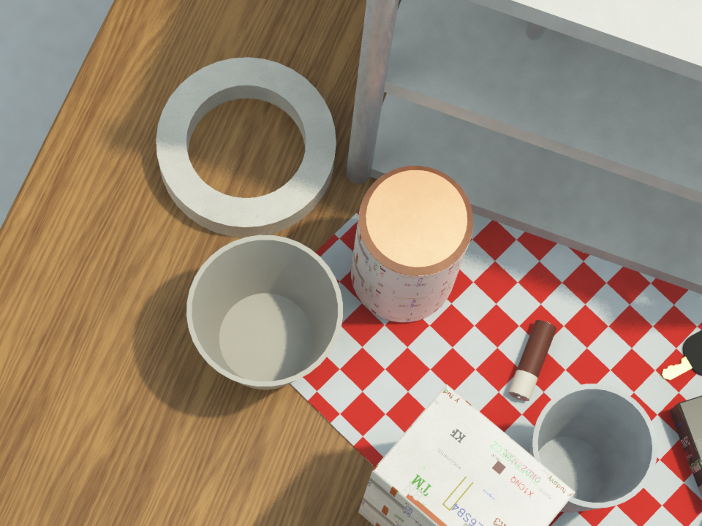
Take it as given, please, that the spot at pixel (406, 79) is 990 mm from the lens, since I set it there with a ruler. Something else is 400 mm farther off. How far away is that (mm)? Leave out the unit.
1390
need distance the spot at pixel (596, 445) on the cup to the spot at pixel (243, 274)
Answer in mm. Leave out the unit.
241
